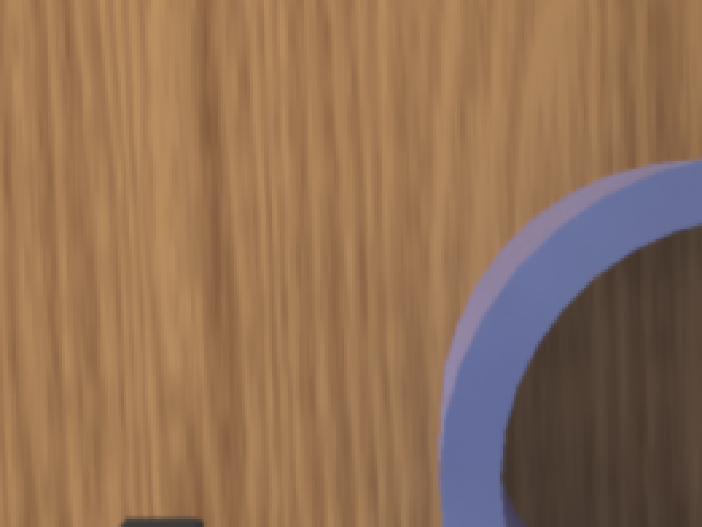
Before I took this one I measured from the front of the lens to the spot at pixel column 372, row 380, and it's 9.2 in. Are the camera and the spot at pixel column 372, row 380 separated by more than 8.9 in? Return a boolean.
true
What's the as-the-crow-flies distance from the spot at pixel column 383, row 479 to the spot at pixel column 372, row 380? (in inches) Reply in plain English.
Measured in 3D, the distance from the spot at pixel column 383, row 479 to the spot at pixel column 372, row 380 is 0.8 in.
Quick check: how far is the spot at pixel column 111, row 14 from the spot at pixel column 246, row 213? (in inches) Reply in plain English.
The 3D distance between the spot at pixel column 111, row 14 and the spot at pixel column 246, row 213 comes to 1.9 in.
